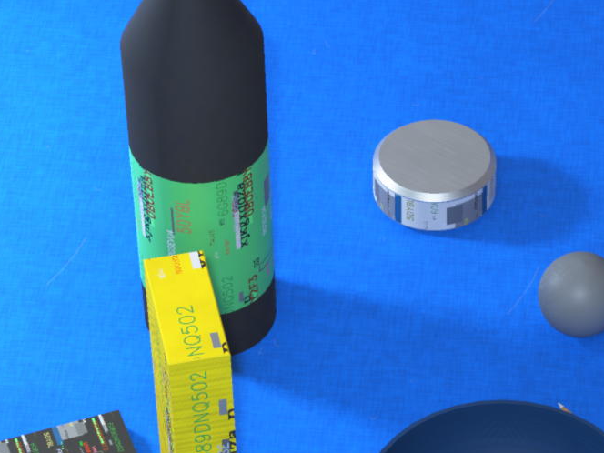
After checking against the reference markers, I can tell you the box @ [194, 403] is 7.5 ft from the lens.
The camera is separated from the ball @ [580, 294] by 8.3 ft.
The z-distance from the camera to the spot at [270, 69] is 9.4 ft.
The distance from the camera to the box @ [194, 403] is 7.5 ft.
